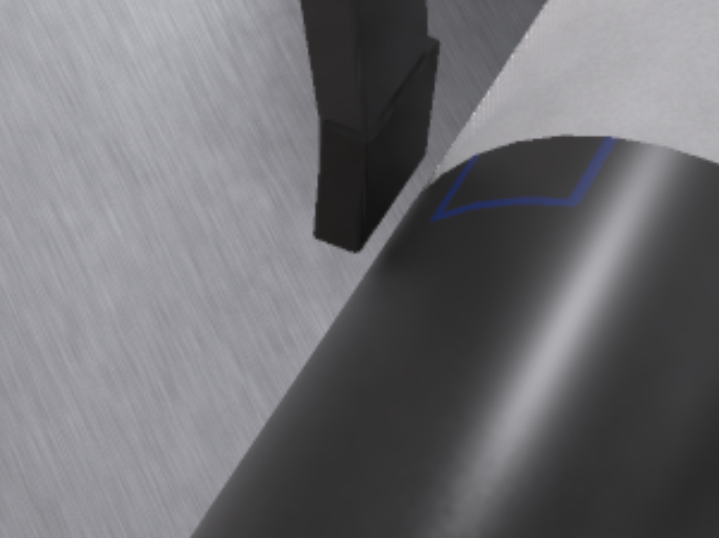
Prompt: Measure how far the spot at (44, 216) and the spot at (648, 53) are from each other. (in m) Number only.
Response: 0.325

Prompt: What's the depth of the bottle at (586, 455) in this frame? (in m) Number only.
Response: 0.275

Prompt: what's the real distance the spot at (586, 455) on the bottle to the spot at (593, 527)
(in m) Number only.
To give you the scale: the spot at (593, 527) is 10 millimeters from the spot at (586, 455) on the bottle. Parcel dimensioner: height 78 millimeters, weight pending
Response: 0.01

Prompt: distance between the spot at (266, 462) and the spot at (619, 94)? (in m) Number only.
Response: 0.074

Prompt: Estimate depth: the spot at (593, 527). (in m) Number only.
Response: 0.258

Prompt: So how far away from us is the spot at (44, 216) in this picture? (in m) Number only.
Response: 0.606

